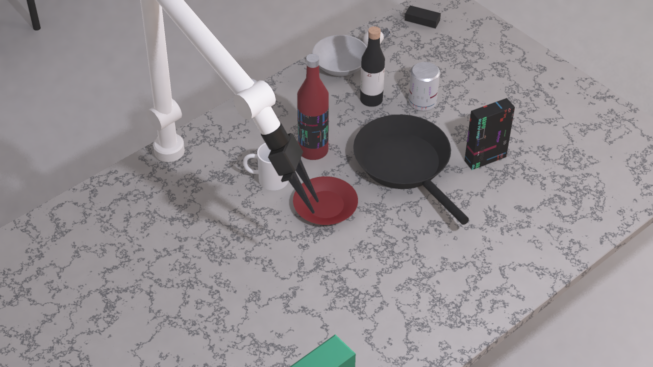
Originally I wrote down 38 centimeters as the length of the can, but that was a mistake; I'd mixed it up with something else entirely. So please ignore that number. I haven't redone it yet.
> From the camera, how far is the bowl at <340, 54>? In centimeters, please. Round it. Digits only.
308
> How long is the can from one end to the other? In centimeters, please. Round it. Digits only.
13
